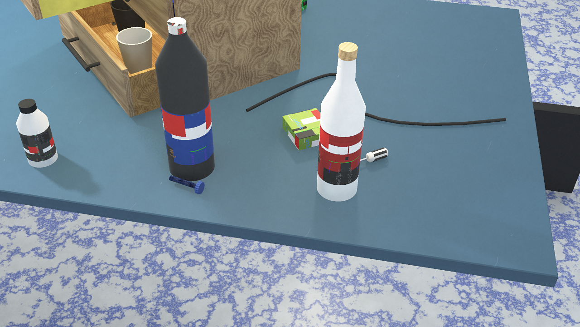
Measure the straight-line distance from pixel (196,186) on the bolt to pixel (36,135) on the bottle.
Approx. 0.32 m
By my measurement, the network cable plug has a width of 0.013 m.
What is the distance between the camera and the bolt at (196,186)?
Approx. 1.2 m
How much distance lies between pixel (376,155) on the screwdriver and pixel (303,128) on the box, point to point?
Approx. 0.16 m
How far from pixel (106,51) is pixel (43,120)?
Approx. 0.21 m
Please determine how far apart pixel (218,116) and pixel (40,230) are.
Approx. 1.22 m
